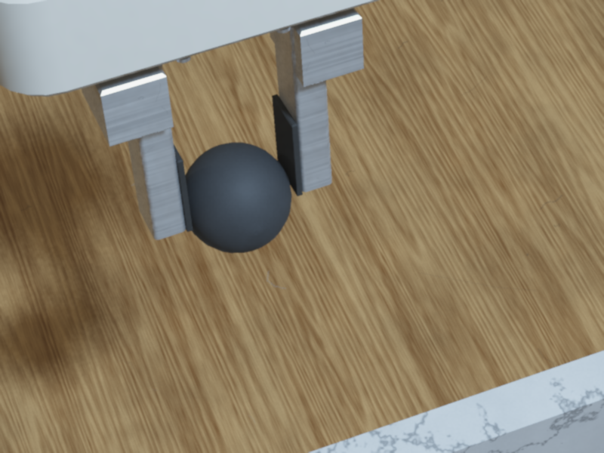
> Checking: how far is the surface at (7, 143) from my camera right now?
95.8 centimetres.
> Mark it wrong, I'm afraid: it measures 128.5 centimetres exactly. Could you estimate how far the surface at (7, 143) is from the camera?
128.5 centimetres.
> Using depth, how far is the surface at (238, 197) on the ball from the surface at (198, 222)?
2.4 centimetres.
